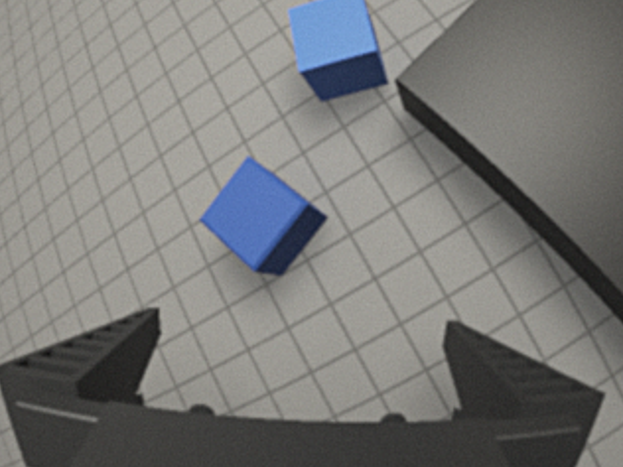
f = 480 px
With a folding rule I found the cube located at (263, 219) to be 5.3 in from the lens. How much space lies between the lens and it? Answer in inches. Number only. 5.3
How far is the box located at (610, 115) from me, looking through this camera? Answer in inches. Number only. 4.3
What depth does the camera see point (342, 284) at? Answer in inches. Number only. 5.9
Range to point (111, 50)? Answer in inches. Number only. 7.7
